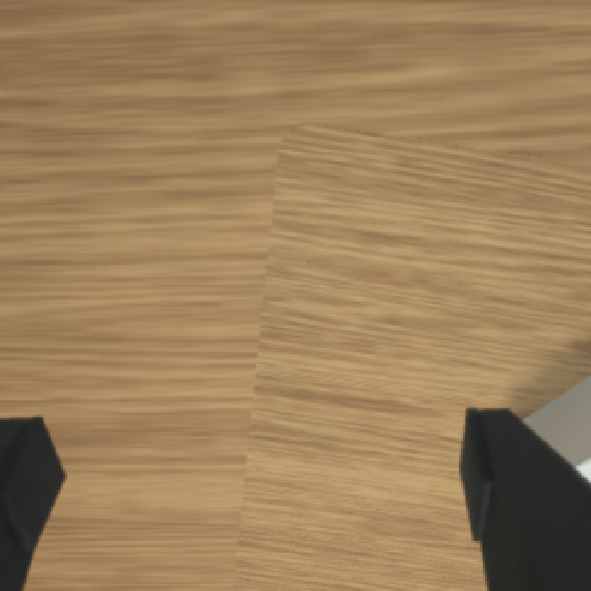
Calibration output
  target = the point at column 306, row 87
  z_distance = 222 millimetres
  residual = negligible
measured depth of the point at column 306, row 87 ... 222 millimetres.
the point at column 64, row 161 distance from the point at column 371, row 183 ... 123 millimetres.
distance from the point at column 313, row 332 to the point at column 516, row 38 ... 152 millimetres.
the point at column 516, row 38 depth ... 203 millimetres.
